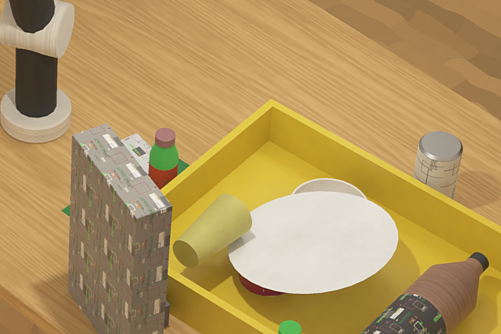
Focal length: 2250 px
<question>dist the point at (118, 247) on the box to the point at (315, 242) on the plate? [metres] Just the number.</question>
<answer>0.38</answer>
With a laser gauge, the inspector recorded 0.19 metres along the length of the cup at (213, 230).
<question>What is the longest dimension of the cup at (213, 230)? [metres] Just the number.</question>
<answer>0.19</answer>
